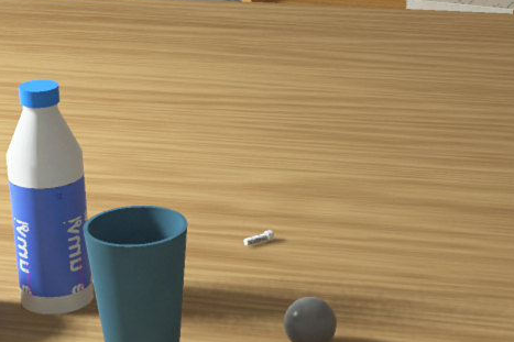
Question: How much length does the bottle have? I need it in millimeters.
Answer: about 185 mm

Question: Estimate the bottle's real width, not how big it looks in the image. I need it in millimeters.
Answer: about 56 mm

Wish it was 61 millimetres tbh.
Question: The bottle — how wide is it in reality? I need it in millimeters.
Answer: about 56 mm

